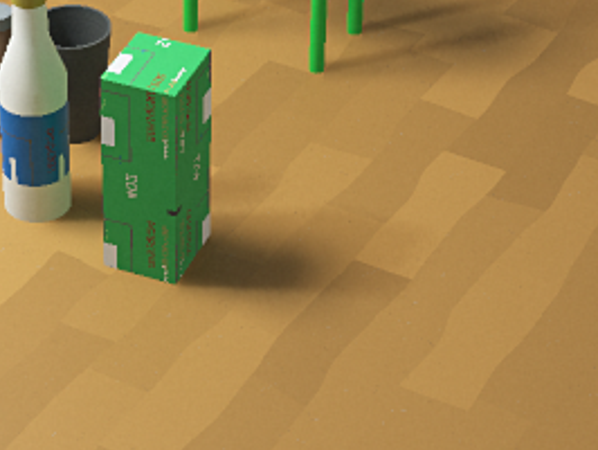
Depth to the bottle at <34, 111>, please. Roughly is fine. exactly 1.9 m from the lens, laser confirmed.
The answer is 1.9 m.
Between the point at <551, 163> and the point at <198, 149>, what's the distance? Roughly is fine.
It comes to 0.4 m.
